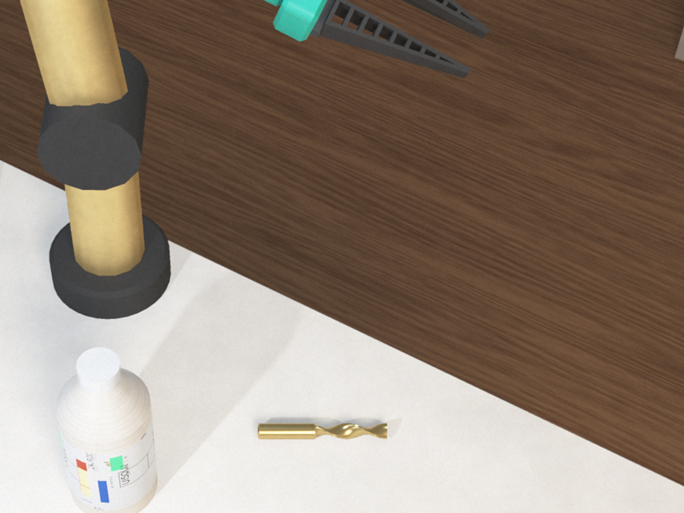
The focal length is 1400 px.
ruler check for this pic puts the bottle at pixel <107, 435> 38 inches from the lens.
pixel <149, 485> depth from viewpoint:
41 inches
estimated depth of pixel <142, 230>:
45.6 inches
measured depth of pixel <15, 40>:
104.1 inches
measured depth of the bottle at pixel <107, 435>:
38 inches
